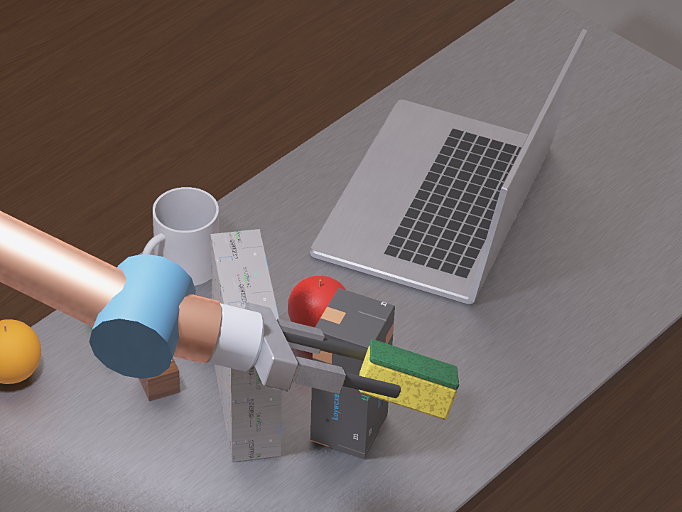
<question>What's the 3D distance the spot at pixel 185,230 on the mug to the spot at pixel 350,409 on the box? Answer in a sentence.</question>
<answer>My estimate is 0.41m.</answer>
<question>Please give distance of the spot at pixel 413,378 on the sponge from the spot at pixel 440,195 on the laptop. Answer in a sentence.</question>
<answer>I'd say 0.65m.</answer>
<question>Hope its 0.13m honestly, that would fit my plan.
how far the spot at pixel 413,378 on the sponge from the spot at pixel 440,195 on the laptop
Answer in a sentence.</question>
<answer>That's roughly 0.65m.</answer>
